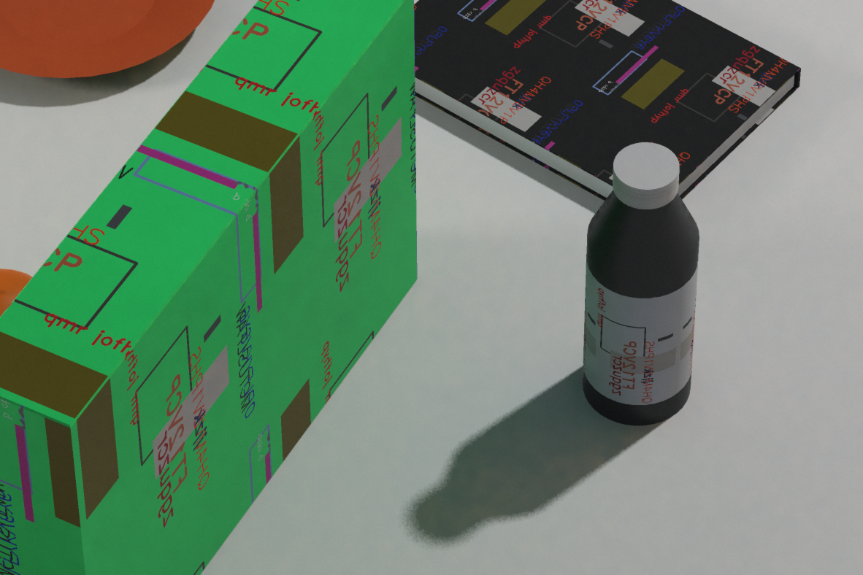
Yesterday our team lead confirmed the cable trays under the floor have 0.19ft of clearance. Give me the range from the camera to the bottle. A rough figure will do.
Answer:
approximately 7ft
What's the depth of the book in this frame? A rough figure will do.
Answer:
approximately 7ft
